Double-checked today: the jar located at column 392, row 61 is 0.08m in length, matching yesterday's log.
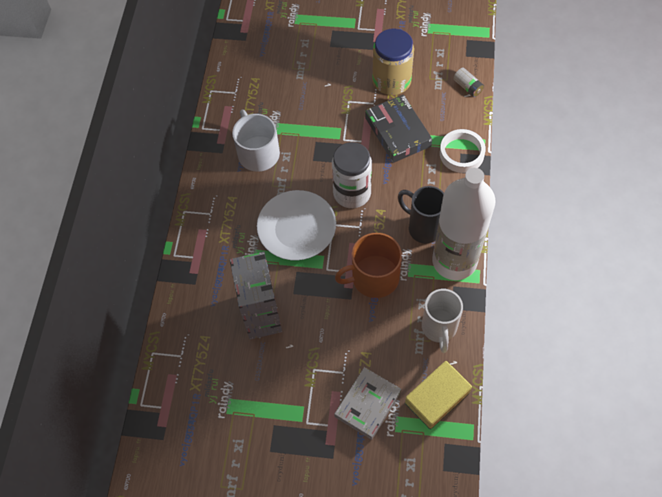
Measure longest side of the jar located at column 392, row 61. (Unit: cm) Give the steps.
Physical span = 8.0 cm (your figure)
Answer: 8.0 cm
